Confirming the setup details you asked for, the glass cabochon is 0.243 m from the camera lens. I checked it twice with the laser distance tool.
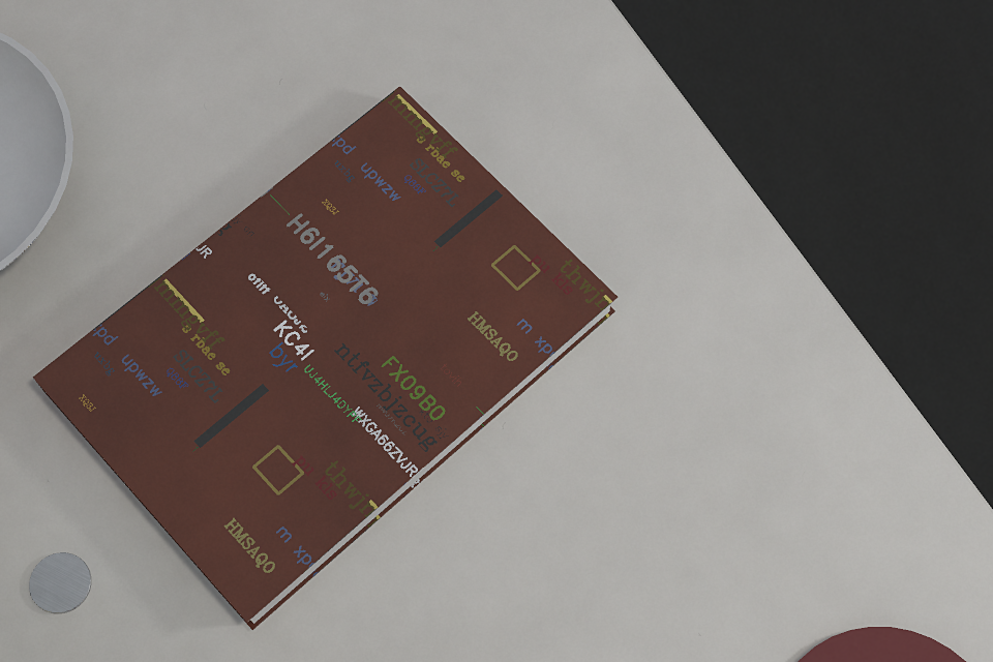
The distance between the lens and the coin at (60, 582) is 0.644 m.
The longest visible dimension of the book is 0.199 m.
